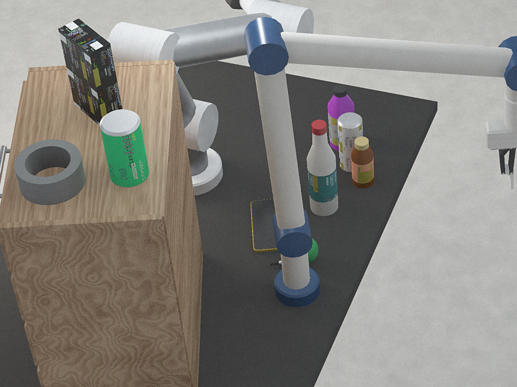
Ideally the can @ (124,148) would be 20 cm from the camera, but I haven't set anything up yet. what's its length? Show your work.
Depth ~ 241.8 cm
Opposite edges: (117, 109), (132, 186)
Span in pixels = sqrt((132 - 117)**2 + (186 - 109)**2) = 78 px
Focal length ~ 1470 px
Real span = depth * span in pixels / focal length = 241.8 * 78 / 1470 = 12.8 cm
